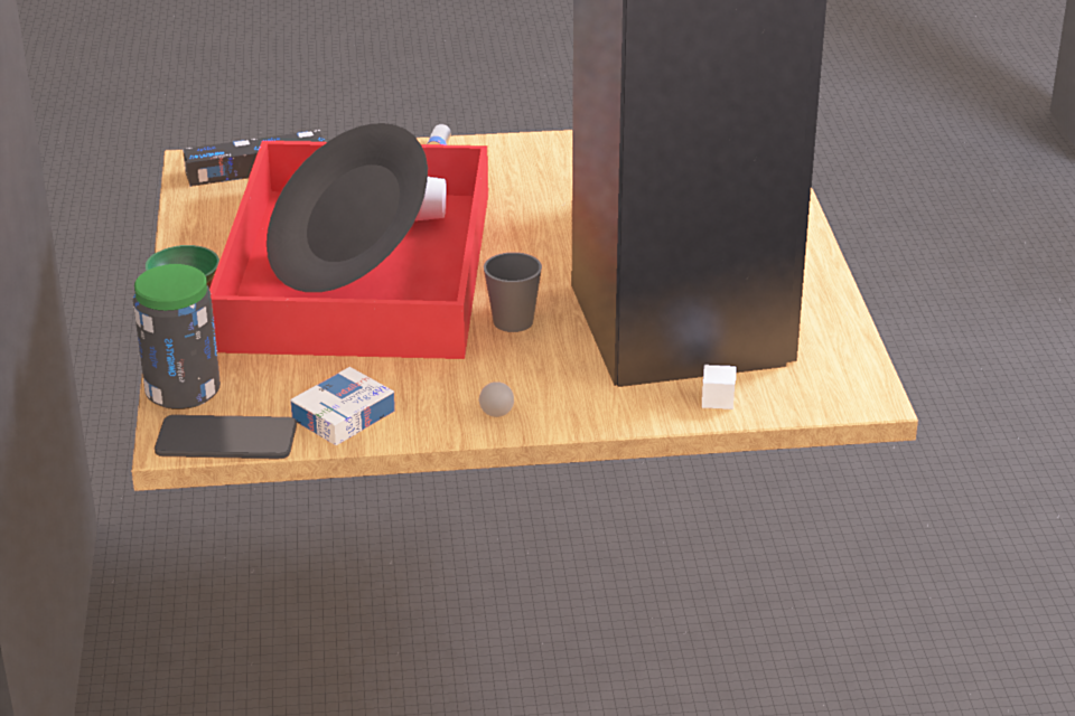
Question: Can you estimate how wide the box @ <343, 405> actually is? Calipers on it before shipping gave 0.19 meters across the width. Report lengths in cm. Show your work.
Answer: Actual span ≈ 19.0 cm (from the question)
No estimate is needed, so the answer is 19.0 cm.
